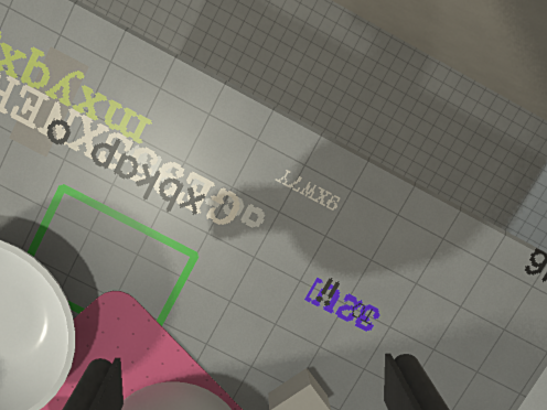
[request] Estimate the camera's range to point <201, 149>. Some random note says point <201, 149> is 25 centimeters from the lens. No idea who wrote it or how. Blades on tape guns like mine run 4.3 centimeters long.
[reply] approx. 25.9 centimeters
